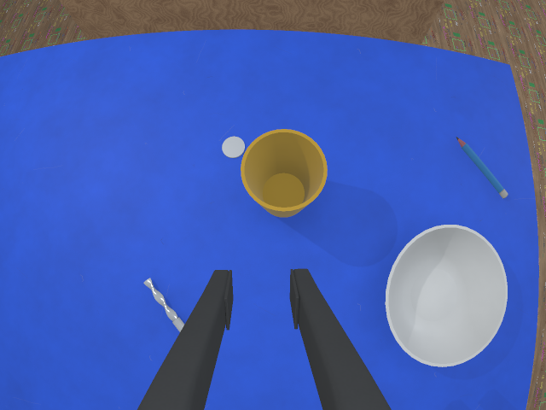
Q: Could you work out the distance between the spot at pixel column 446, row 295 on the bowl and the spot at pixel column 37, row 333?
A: Approx. 469mm.
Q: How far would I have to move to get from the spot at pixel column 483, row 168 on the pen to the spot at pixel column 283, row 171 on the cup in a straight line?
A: Approx. 235mm.
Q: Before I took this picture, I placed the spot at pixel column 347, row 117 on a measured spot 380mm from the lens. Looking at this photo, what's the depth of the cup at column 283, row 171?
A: Approx. 359mm.
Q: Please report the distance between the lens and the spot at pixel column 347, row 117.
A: 380mm.
